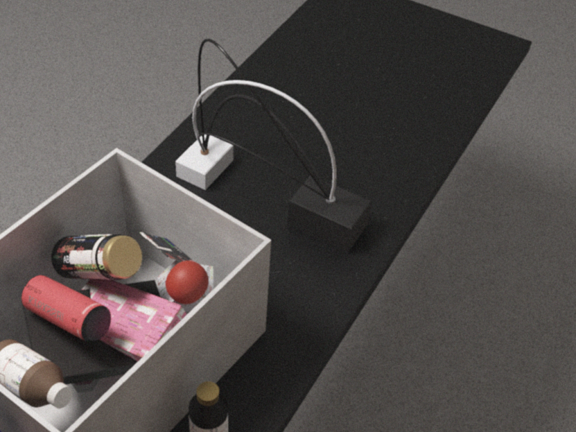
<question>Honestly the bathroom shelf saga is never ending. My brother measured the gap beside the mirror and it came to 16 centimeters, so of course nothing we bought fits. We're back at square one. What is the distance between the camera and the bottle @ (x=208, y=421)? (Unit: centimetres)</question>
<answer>The bottle @ (x=208, y=421) sits about 113.4 centimeters away.</answer>
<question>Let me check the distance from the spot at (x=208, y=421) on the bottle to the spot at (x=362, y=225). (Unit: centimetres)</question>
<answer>It comes to 50.2 centimeters.</answer>
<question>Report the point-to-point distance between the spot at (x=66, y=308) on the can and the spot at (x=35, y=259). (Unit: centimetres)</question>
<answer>About 16.1 centimeters.</answer>
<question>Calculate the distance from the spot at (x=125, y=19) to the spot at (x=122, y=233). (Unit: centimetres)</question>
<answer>~218.8 centimeters</answer>
